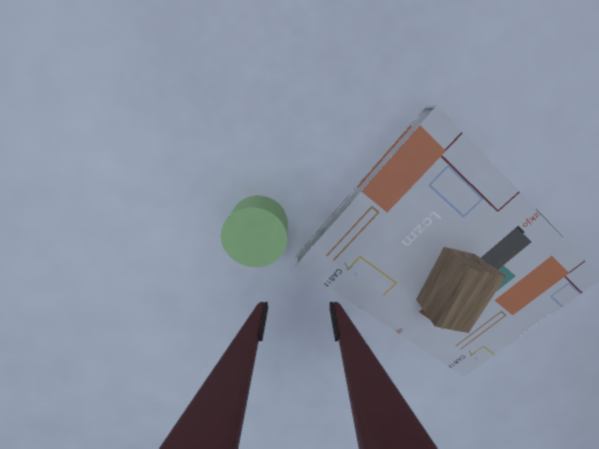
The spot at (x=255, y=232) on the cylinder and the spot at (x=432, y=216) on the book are 0.146 m apart.
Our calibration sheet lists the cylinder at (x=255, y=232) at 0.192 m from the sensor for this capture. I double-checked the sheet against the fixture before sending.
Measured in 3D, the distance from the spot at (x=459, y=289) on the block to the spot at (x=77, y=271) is 0.336 m.
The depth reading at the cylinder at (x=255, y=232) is 0.192 m.
